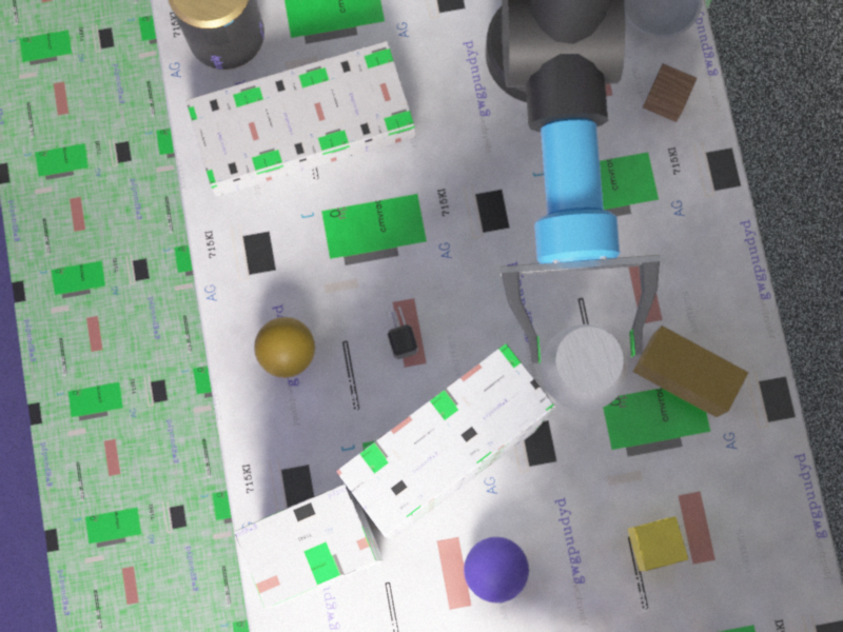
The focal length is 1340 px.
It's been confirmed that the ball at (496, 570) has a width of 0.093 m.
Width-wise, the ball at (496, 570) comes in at 0.093 m.
